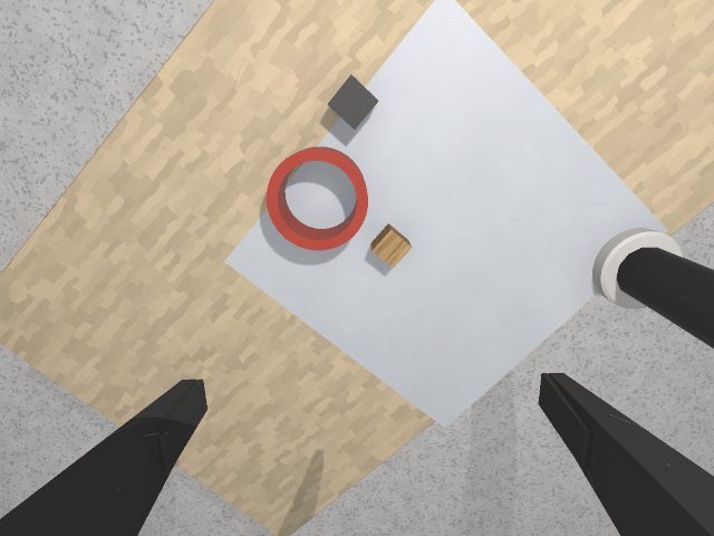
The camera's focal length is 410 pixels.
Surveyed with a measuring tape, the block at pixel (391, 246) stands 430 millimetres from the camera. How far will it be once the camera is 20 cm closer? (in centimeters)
That comes to 23 cm.

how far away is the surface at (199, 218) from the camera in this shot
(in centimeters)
It's 44.9 cm away.

